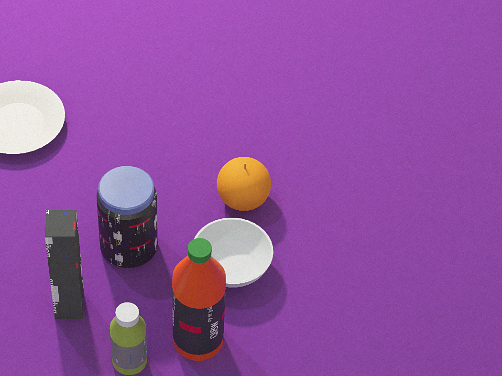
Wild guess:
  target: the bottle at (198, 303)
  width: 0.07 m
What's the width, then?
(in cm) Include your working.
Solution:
Distance from the camera ≈ 189.4 cm
Edge pixels: (172, 299), (224, 299)
Apparent size = 224 - 172 = 52 px
Focal length ≈ 1470 px
Real size = distance from the camera * apparent size / focal length = 189.4 * 52 / 1470 = 6.7 cm
